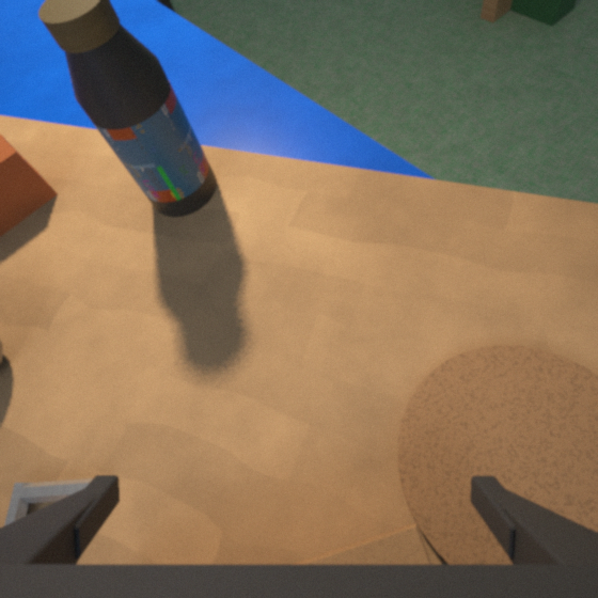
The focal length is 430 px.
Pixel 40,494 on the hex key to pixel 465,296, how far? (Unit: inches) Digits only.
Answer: 8.9
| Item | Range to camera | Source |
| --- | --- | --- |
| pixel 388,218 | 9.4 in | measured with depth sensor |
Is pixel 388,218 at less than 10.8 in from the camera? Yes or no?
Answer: Yes.
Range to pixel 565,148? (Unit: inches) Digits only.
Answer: 49.7
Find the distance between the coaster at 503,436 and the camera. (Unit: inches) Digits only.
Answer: 6.9
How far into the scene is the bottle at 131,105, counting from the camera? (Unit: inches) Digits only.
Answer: 7.8
